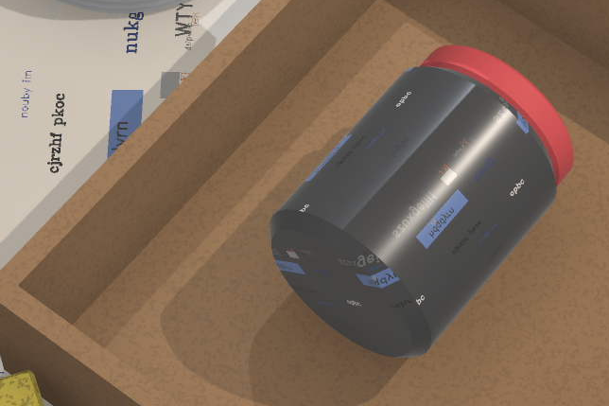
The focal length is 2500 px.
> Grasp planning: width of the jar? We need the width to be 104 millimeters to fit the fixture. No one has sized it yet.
86 millimeters
